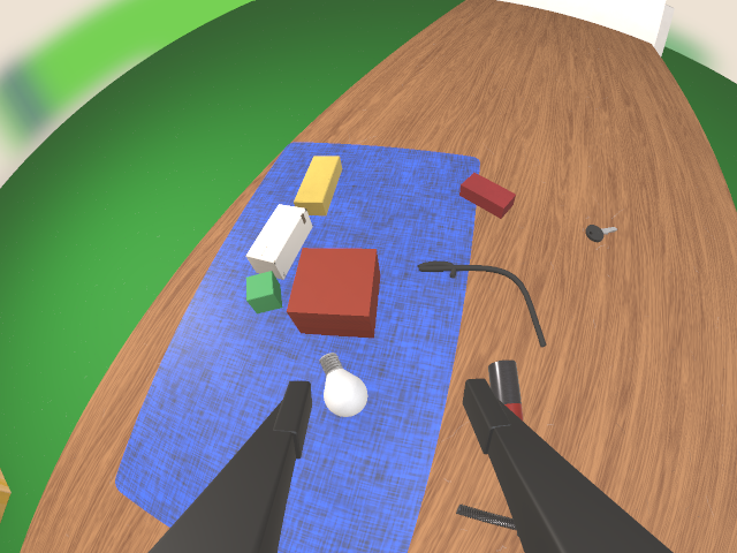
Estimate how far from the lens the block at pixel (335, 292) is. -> 25.1 cm
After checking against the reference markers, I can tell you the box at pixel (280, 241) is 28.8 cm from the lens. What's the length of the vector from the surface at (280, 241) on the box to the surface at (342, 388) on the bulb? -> 13.9 cm
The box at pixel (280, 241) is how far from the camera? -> 28.8 cm
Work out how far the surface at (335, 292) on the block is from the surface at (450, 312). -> 9.1 cm
